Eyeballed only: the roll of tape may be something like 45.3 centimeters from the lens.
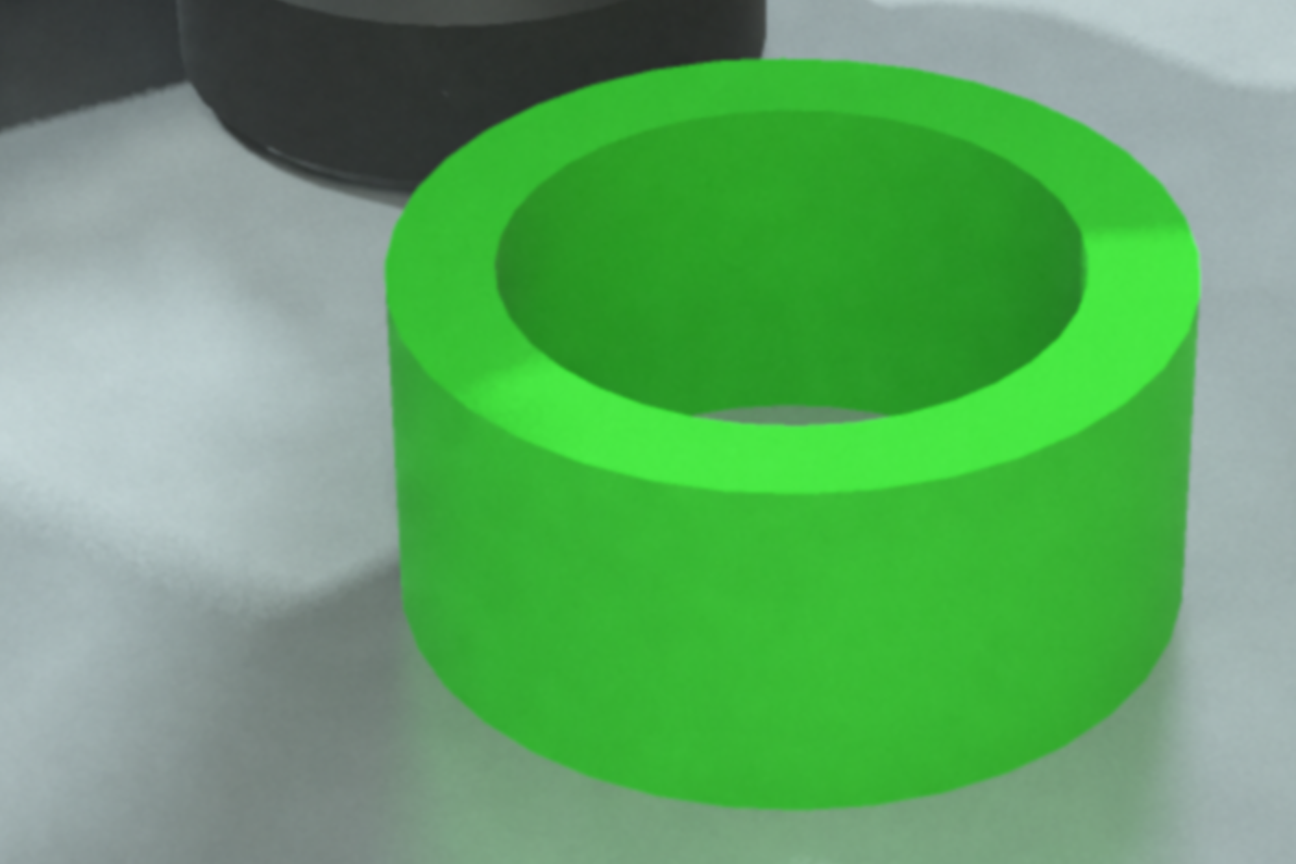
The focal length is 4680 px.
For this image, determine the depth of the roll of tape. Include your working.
Physical size ≈ 10.0 cm
Endpoints: (393, 435), (1190, 435)
Apparent size = 1190 - 393 = 797 px
Depth = focal length × physical size / apparent size = 4680 × 10.0 / 797 = 58.7 cm
